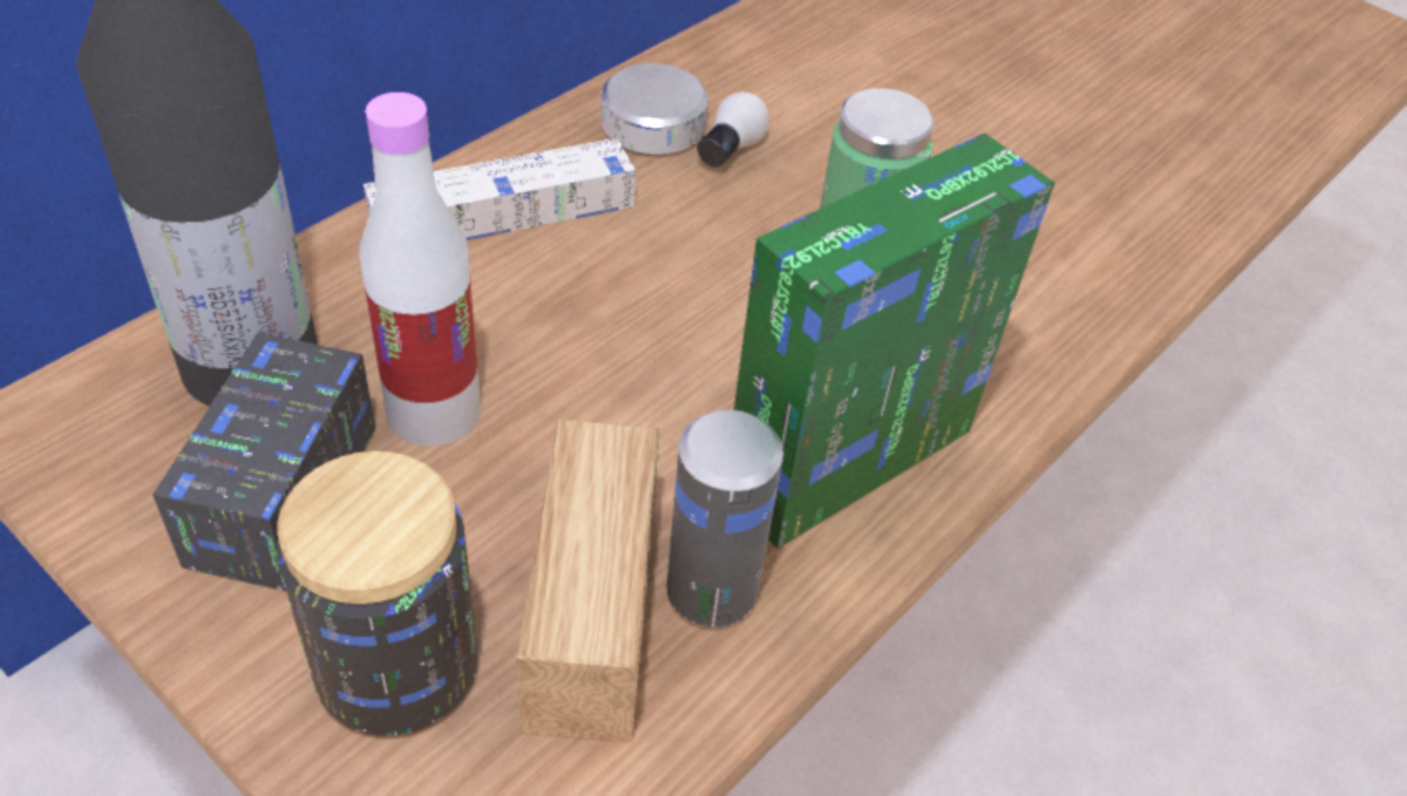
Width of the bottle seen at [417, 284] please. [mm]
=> 58mm
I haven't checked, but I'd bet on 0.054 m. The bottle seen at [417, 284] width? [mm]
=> 58mm
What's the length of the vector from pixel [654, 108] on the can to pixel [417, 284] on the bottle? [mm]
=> 362mm
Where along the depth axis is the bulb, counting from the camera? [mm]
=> 1001mm
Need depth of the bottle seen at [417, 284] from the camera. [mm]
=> 705mm
